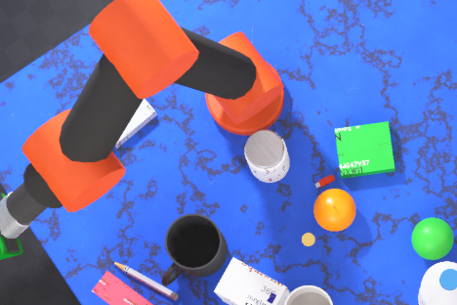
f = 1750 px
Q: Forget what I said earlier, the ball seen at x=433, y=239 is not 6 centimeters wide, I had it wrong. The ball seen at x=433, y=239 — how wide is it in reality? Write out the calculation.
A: Depth: about 273.5 cm
Opposite edges: (417, 253), (446, 224)
Apparent size = sqrt((446 - 417)^2 + (253 - 224)^2) = 41 px
True size = depth * apparent size / focal length = 273.5 * 41 / 1750 = 6.4 cm
